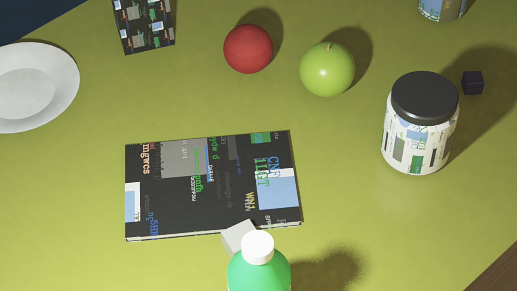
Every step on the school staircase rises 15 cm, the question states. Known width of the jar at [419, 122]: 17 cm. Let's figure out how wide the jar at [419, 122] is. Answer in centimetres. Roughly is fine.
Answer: 17 cm
